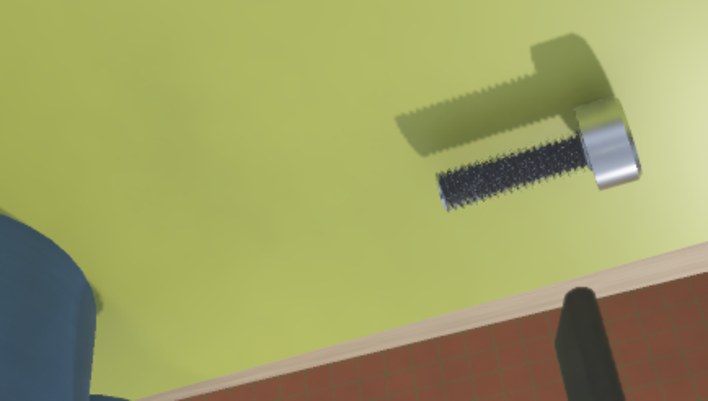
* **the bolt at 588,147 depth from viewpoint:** 27.2 cm
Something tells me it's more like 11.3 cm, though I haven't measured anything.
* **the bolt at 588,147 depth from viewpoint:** 27.2 cm
